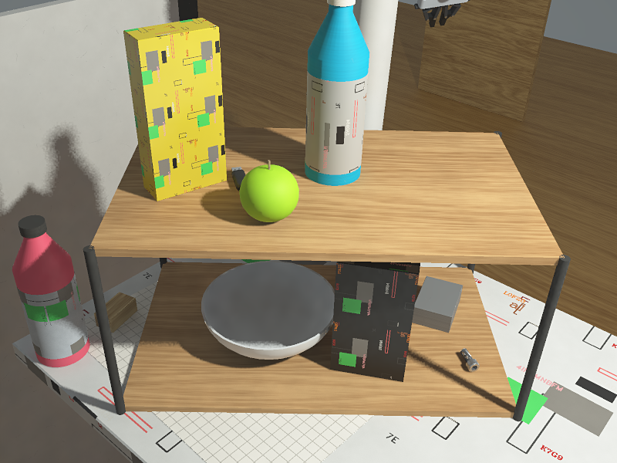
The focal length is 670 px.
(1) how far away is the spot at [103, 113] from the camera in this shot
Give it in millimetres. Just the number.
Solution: 1260
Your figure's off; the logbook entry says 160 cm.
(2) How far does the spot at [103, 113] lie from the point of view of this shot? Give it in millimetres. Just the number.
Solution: 1600
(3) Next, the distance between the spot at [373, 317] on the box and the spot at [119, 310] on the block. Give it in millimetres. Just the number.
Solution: 465
